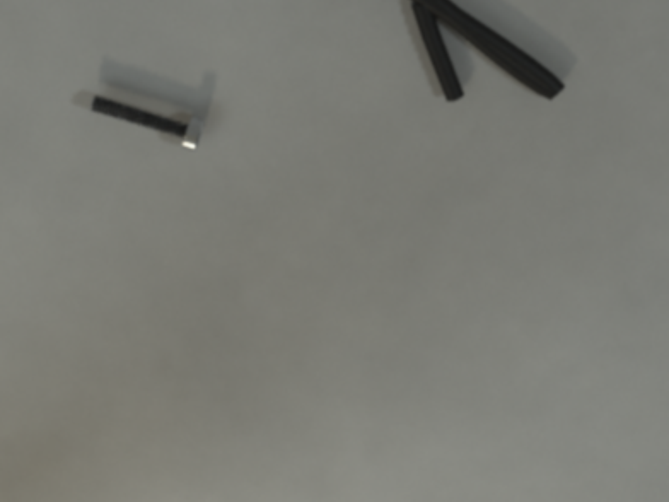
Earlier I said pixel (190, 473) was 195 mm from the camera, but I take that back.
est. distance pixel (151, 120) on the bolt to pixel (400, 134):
81 mm
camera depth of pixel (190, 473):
524 mm
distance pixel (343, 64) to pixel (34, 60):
100 mm
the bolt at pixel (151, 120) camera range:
435 mm
